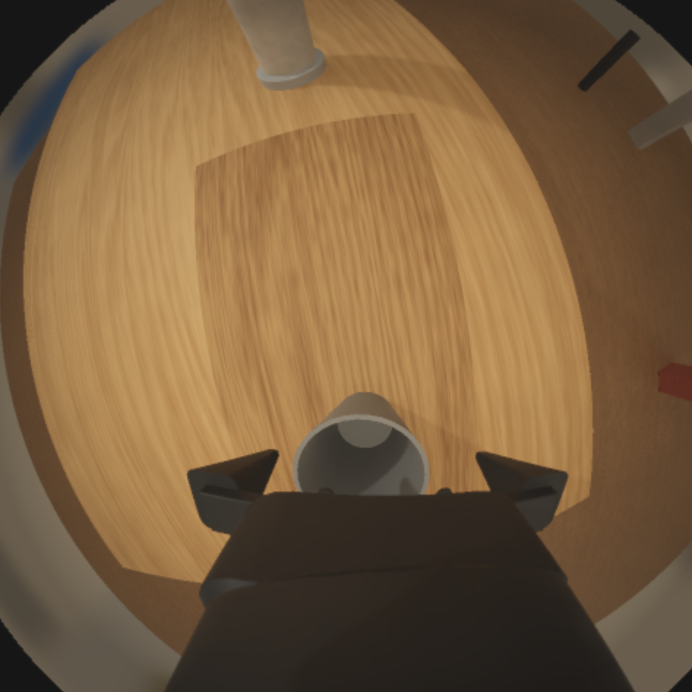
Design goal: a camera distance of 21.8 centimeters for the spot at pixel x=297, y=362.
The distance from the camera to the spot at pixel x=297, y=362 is 26.3 centimeters.
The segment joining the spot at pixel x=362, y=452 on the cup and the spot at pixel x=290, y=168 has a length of 30 centimeters.
